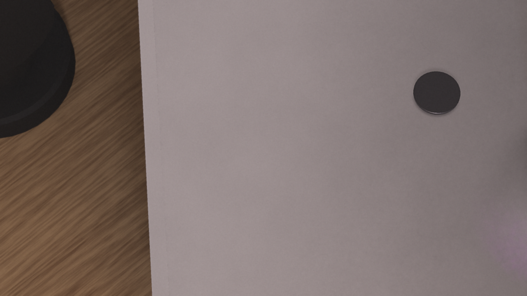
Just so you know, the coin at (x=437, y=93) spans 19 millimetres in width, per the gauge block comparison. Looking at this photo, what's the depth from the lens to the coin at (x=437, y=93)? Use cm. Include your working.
True size = 1.9 cm (from the question)
Opposite edges: (413, 92), (460, 92)
Size in pixels = 460 − 413 = 47 px
Focal length ≈ 1200 px
Distance = focal length × true size ÷ size in pixels = 1200 × 1.9 ÷ 47 = 48.5 cm
